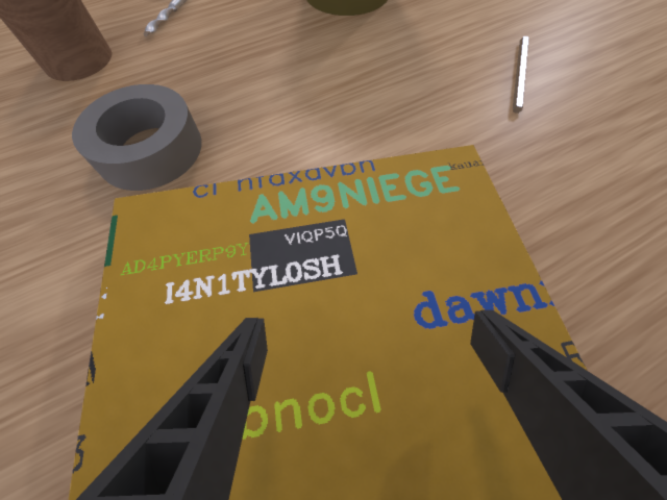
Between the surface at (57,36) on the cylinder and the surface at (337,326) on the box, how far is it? 22.1 cm
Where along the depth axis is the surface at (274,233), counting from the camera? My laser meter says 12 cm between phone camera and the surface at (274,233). 12 cm
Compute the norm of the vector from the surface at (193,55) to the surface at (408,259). 18 cm
